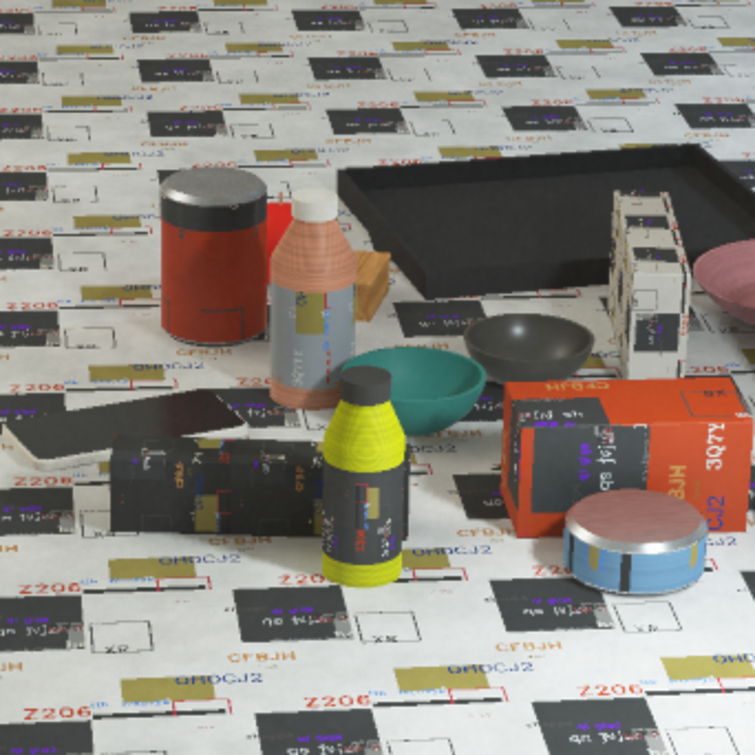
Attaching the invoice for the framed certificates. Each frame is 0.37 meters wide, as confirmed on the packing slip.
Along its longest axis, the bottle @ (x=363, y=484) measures 0.13 meters.
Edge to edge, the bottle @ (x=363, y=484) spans 0.05 meters.
